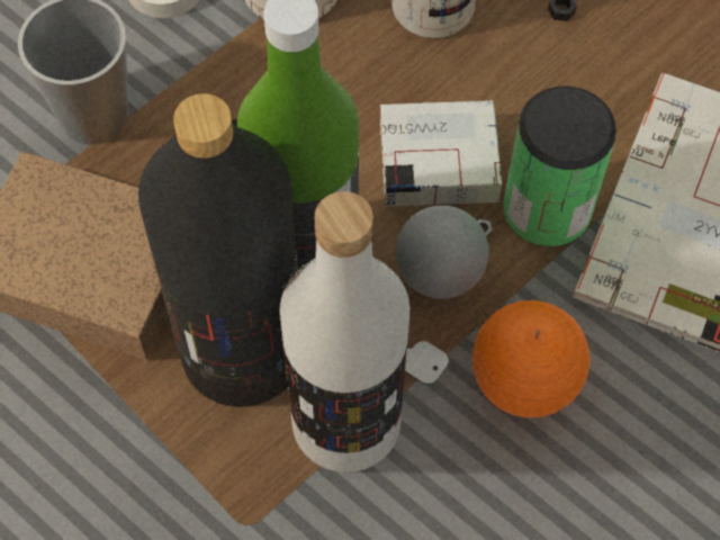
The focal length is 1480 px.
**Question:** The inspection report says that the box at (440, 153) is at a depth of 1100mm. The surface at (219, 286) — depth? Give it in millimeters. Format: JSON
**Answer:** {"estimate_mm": 864}

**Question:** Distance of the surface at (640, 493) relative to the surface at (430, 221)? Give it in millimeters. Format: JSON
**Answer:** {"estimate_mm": 237}

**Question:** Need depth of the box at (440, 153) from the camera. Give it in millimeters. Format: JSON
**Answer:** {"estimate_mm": 1100}

